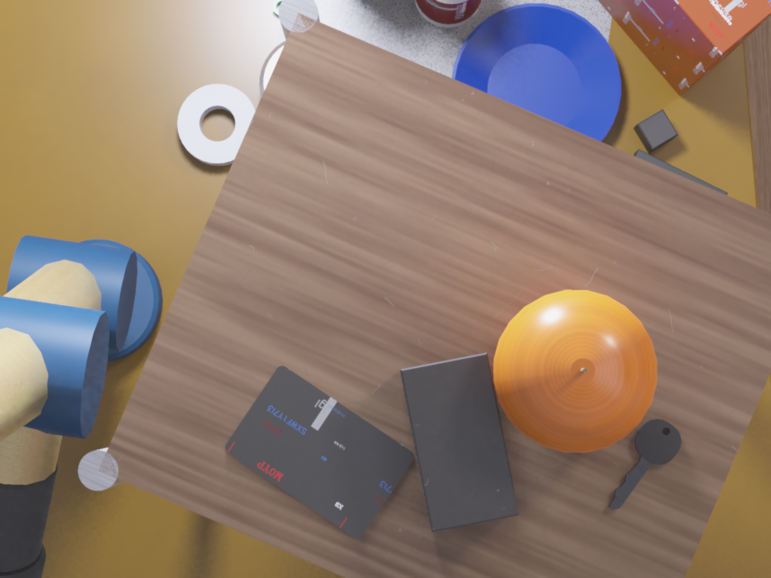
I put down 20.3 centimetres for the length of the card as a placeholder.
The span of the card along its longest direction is 8.6 centimetres.
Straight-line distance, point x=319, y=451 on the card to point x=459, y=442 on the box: 8 centimetres.
